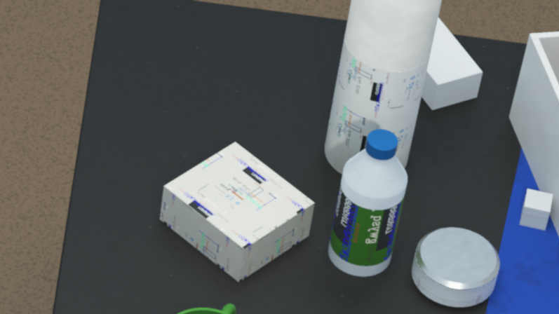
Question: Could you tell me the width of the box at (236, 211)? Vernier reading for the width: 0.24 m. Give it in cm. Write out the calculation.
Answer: True size ≈ 24.0 cm (given)
So the width is 24.0 cm.
